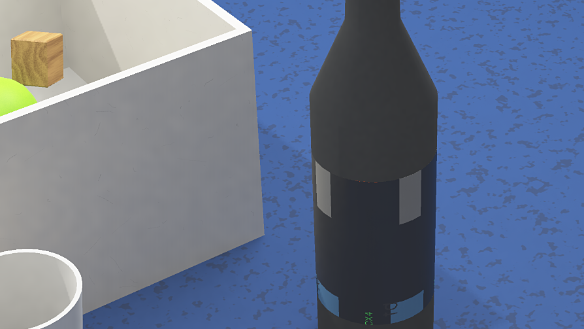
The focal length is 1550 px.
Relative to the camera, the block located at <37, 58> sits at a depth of 44.5 inches.
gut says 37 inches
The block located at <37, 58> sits 44.5 inches from the camera.
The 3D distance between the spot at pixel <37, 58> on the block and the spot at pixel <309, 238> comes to 9.4 inches.
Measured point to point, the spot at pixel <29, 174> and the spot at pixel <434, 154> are 10 inches apart.
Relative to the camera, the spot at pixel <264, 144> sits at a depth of 47.7 inches.
